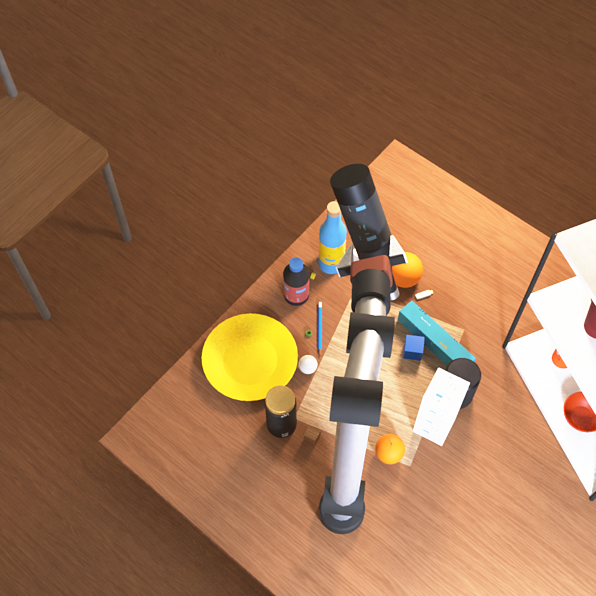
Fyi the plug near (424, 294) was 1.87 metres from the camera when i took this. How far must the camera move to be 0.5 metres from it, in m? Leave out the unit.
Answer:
1.37
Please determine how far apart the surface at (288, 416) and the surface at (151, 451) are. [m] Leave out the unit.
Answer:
0.28
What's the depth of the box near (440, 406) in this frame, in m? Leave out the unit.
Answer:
1.58
